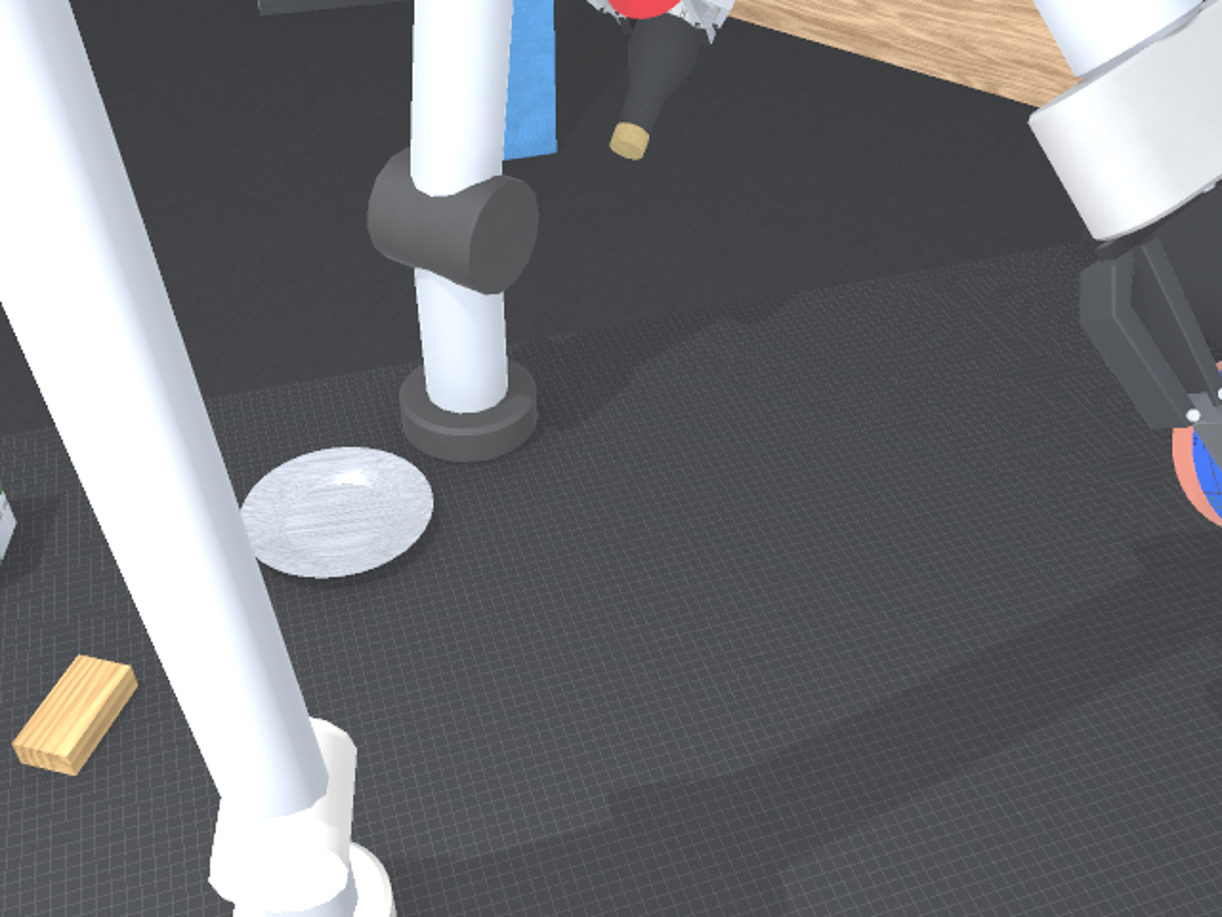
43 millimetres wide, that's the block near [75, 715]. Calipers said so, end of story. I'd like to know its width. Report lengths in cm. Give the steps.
True span: about 4.3 cm (as stated)
There's nothing to calculate: the width is 4.3 cm.
